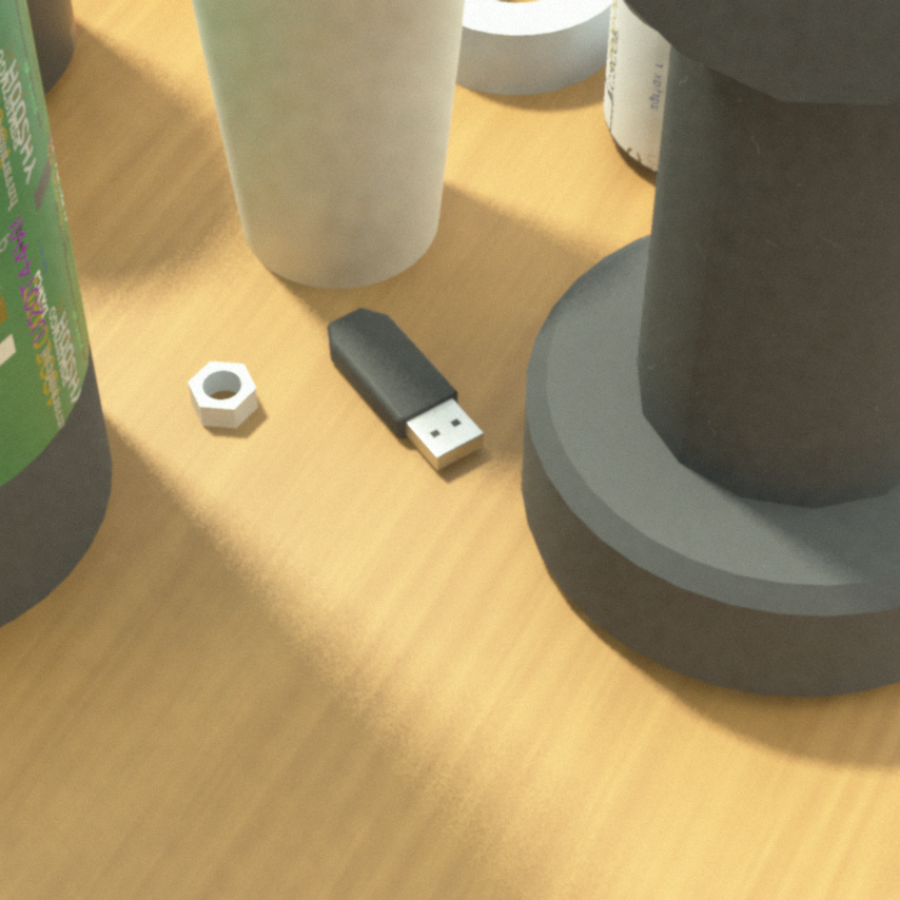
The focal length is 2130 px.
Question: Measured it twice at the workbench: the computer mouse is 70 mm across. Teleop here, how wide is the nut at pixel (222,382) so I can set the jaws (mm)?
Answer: 14 mm.

